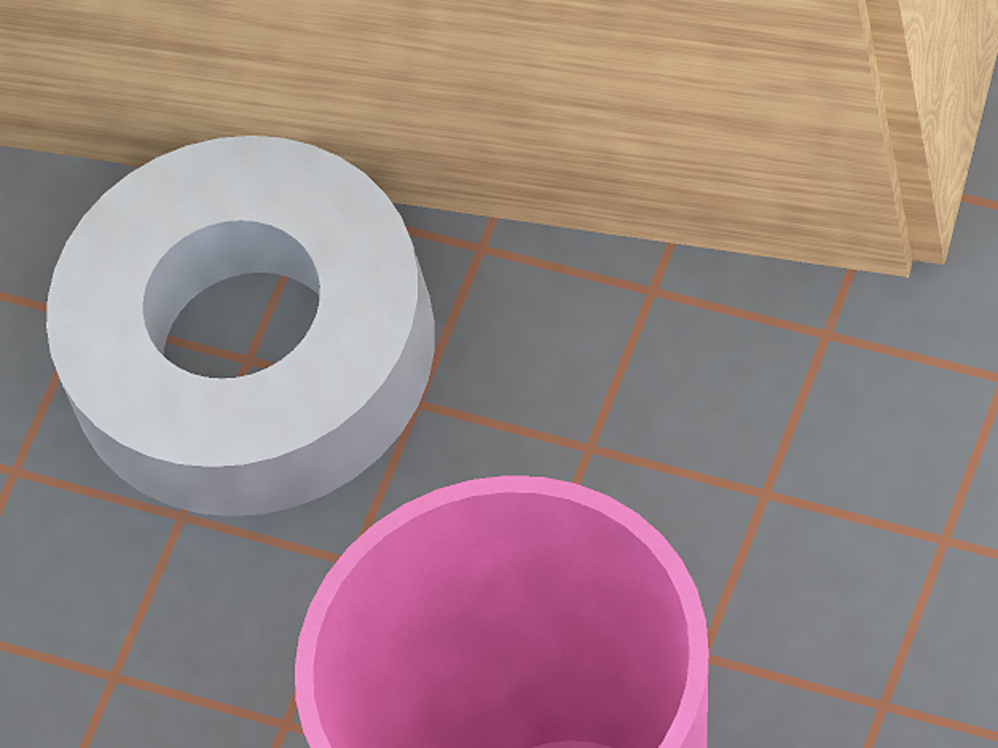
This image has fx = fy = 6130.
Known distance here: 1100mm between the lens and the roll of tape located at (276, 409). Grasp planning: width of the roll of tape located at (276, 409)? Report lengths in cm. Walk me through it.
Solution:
Depth = 110.0 cm (your figure)
Edges: (67, 396), (414, 256)
Span in the image = √((414 - 67)² + (396 - 256)²) = 374 px
Real span = depth × span in the image / focal length = 110.0 × 374 / 6130 = 6.7 cm
